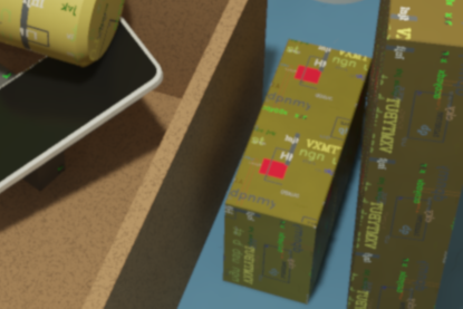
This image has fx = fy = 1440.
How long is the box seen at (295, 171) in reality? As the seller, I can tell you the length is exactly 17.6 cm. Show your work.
Actual span ~ 17.6 cm (from the question)
There's nothing to calculate: the length is 17.6 cm.
